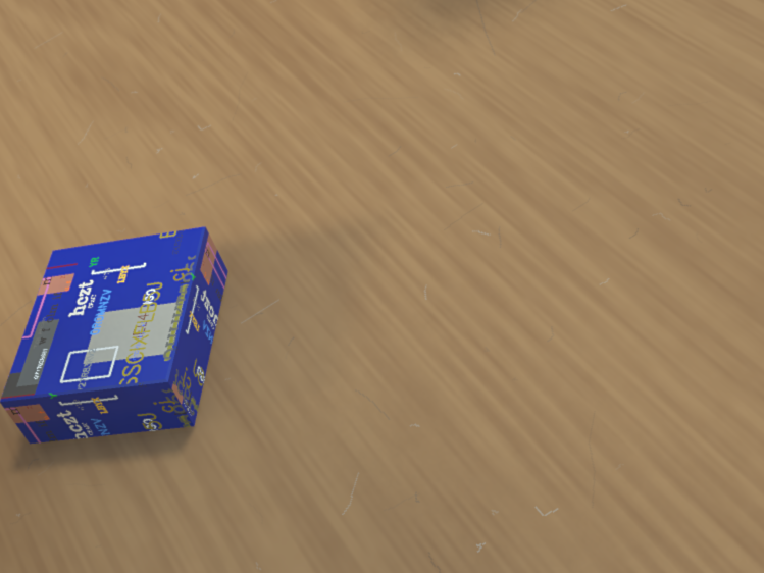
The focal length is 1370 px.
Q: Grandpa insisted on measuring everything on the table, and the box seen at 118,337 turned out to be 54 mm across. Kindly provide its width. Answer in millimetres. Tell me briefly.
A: In reality, the box seen at 118,337 is 54 mm wide.
